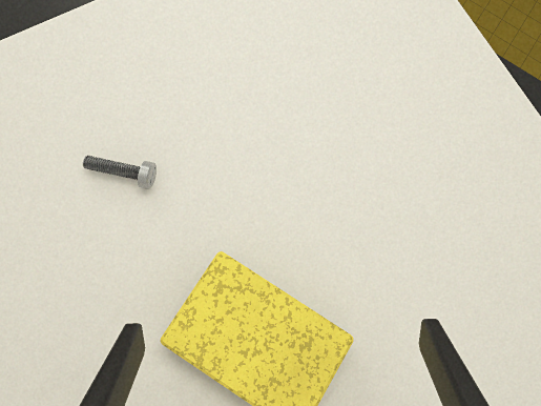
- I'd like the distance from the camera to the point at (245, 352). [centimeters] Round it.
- about 28 cm
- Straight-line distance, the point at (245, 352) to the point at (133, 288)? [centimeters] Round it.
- about 9 cm
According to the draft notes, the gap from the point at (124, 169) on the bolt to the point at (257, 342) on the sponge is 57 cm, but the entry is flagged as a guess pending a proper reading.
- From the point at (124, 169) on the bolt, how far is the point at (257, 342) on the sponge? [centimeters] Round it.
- about 15 cm
